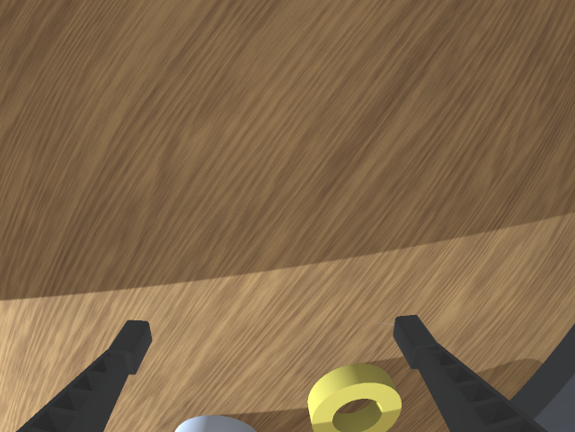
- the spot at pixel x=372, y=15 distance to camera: 6.3 inches
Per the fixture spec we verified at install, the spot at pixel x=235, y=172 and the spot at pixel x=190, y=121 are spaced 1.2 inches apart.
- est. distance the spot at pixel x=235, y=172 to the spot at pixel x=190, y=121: 1.2 inches
